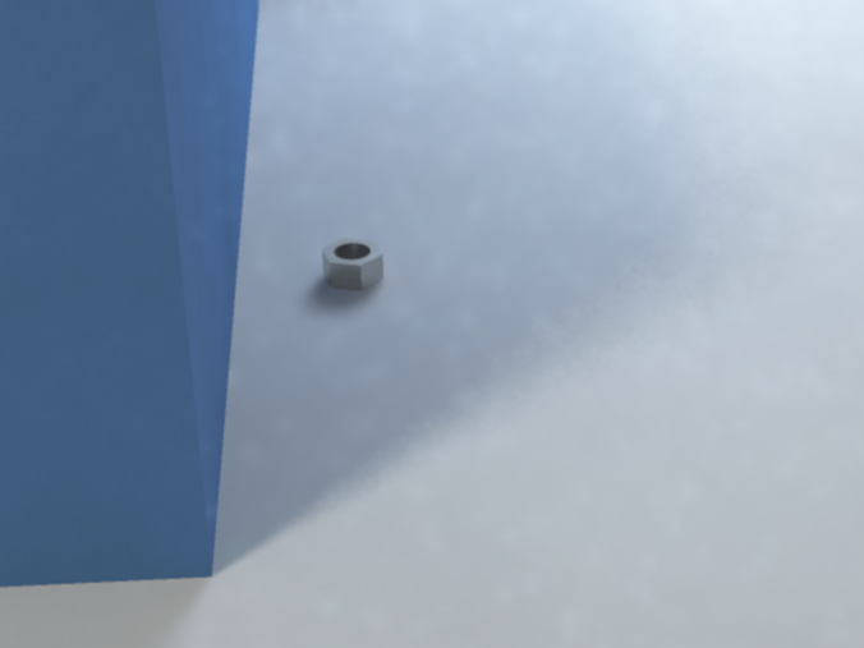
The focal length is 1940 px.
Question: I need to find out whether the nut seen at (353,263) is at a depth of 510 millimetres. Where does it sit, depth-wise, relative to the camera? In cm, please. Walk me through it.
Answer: Physical size ≈ 1.4 cm
Opposite edges: (324, 263), (382, 263)
Size in the image = 382 - 324 = 58 px
Depth = focal length · physical size / size in the image = 1940 · 1.4 / 58 = 46.8 cm
